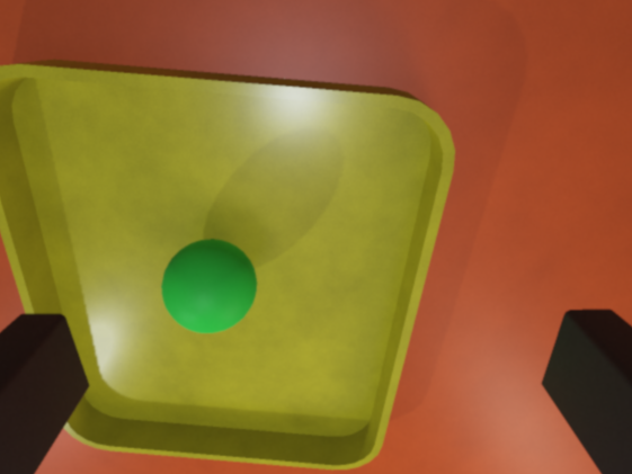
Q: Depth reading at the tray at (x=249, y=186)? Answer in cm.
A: ~23.8 centimetres
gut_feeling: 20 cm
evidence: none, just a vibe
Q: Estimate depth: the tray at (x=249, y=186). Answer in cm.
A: ~23.8 centimetres
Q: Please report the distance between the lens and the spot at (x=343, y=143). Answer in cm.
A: ~22.5 centimetres
